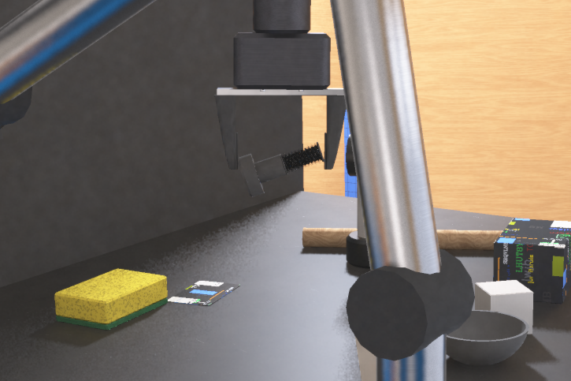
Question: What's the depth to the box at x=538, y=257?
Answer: 132 cm.

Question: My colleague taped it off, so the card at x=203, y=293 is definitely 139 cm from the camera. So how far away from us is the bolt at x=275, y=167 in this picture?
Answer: 109.4 cm.

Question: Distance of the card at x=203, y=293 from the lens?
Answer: 139 cm.

